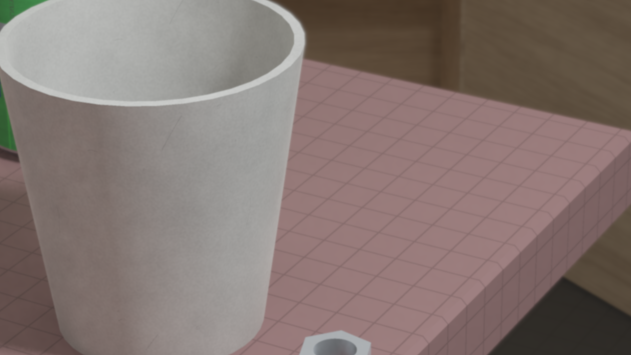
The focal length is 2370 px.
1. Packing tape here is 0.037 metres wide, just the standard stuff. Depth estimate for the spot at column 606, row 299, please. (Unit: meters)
2.483 metres
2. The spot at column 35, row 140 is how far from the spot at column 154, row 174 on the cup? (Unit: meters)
0.037 metres
